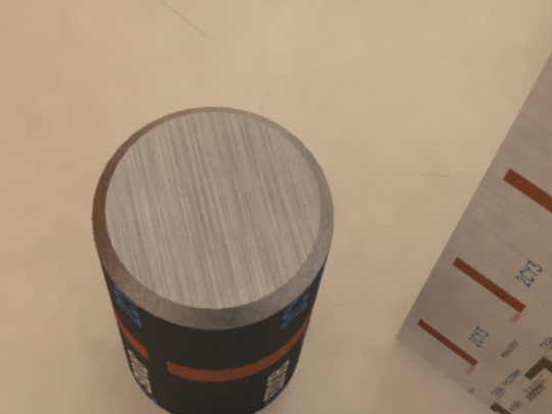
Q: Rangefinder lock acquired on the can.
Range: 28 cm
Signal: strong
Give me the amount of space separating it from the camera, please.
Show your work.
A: Distance = 28.0 cm (your figure)
So the depth is 28.0 cm.
